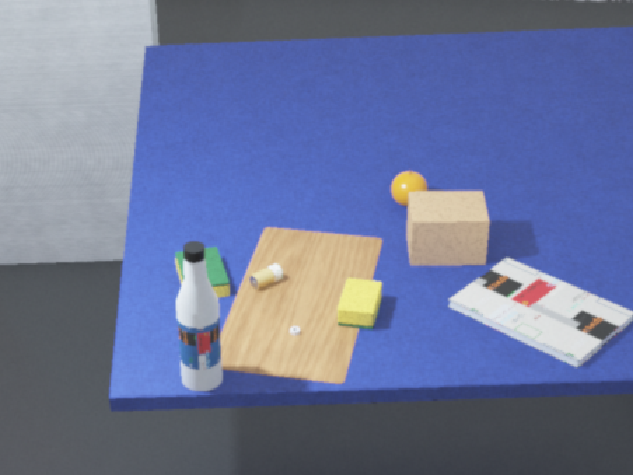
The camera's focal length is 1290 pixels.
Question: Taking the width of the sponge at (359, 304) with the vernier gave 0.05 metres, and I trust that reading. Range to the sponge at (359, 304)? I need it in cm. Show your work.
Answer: True span = 5.0 cm (your figure)
Edge pixels: (340, 301), (379, 306)
Span in pixels = sqrt((379 - 340)**2 + (306 - 301)**2) = 39 px
Depth = focal length * true span / span in pixels = 1290 * 5.0 / 39 = 165.4 cm
